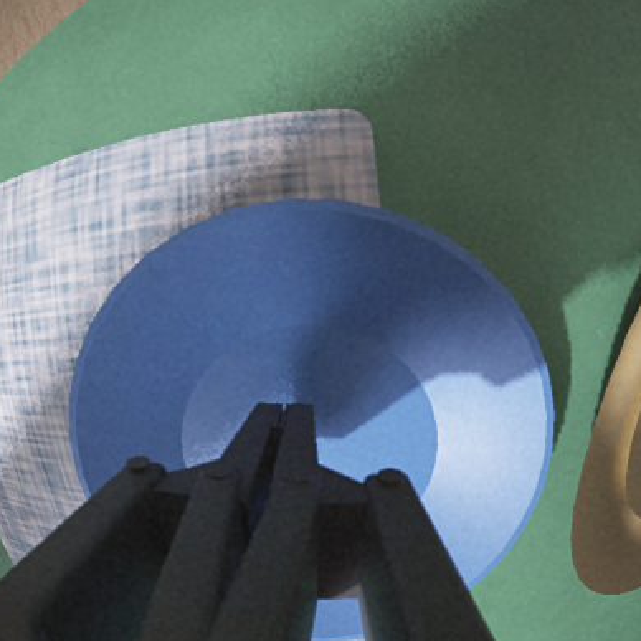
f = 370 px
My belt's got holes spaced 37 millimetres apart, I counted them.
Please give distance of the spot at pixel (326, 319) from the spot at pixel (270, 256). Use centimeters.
2.6
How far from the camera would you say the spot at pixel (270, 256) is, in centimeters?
9.7
